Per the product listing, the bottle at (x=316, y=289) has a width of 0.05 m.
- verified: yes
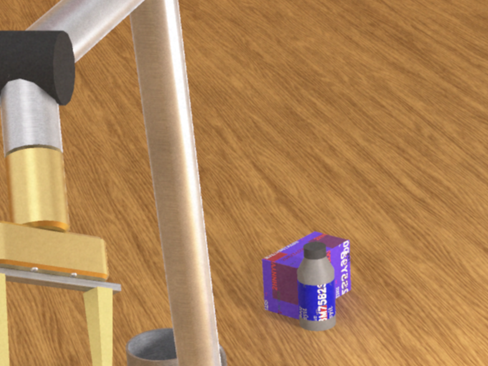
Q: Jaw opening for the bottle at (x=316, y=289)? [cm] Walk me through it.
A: Actual size ≈ 5.0 cm (given)
No estimate is needed, so the answer is 5.0 cm.
